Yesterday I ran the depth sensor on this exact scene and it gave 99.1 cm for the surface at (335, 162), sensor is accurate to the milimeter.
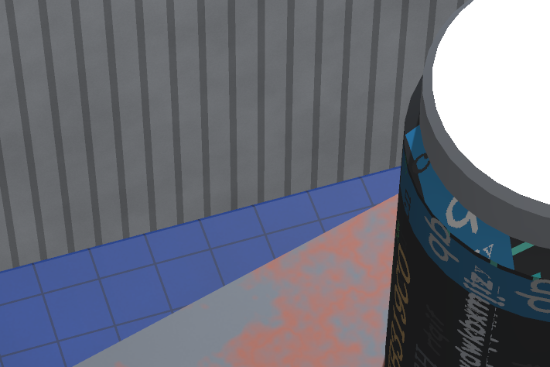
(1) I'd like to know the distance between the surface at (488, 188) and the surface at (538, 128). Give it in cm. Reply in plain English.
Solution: 1.5 cm
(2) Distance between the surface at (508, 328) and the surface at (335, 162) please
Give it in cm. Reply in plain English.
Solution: I get 59.9 cm.
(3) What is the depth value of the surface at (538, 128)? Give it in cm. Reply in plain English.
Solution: That's 37.6 cm.
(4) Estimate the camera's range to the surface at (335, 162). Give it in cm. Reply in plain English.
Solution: Depth: 99.1 cm.
